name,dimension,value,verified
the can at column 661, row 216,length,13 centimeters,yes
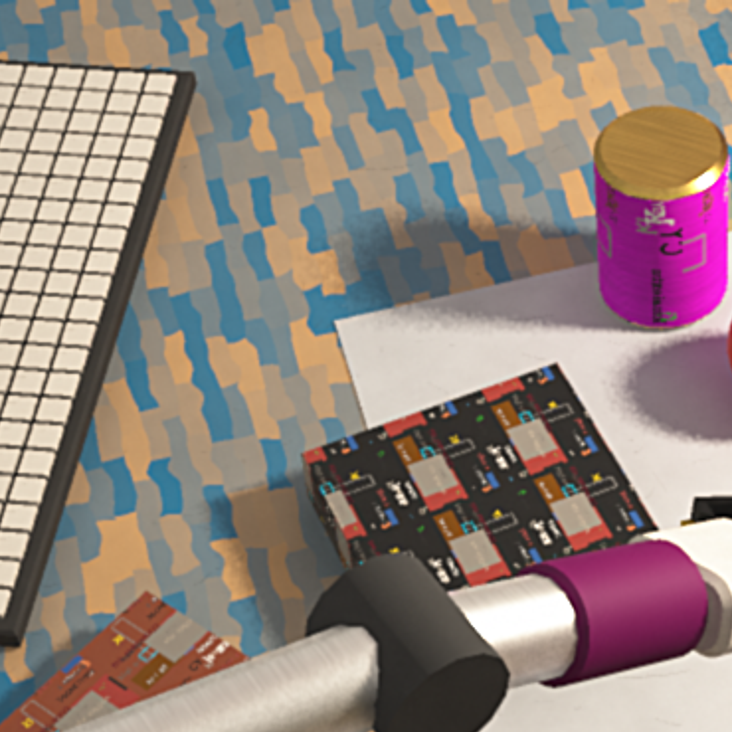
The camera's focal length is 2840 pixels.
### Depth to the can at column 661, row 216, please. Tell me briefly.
160 centimeters.

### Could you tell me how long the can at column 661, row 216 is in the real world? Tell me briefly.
13 centimeters end to end.

